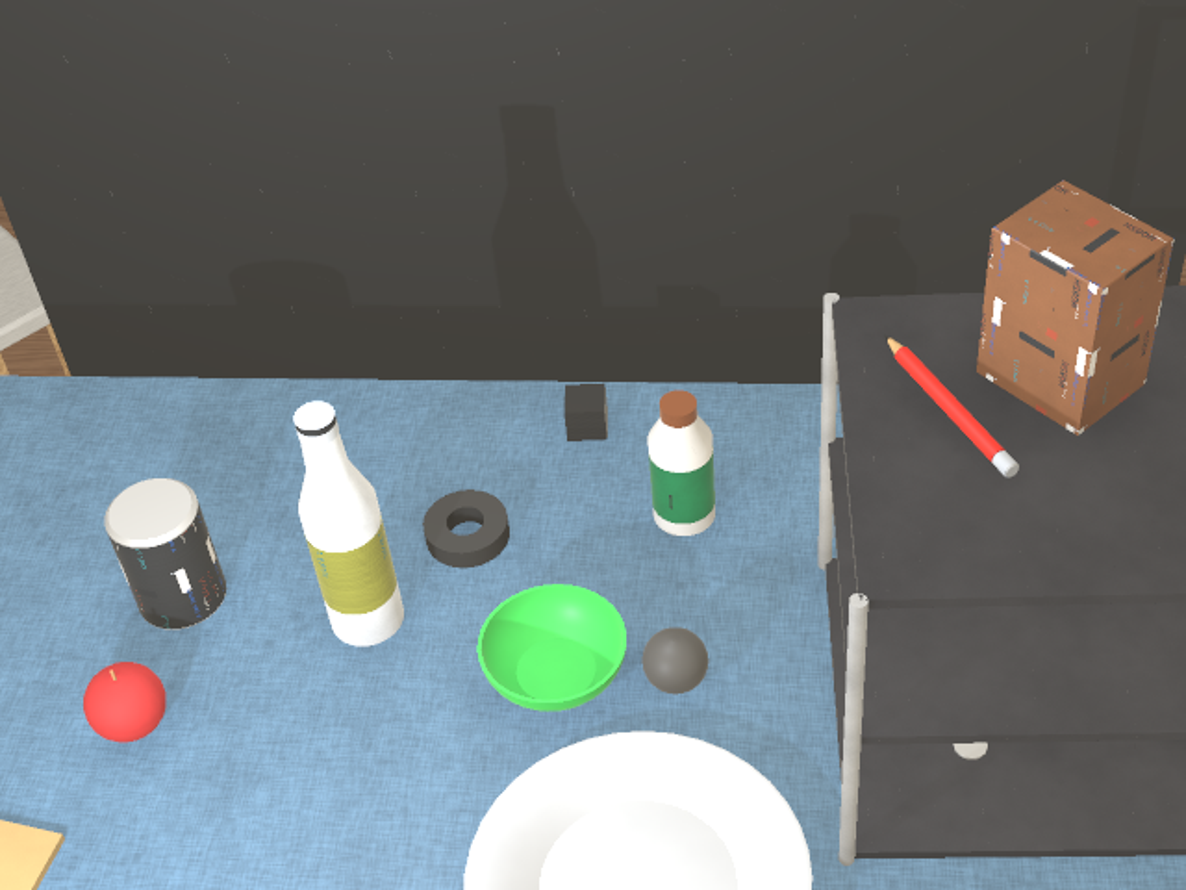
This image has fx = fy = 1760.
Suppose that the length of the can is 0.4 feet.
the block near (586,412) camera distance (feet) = 4.9
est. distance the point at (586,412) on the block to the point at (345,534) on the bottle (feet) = 0.9
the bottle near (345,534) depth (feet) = 4.2
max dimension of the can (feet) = 0.4
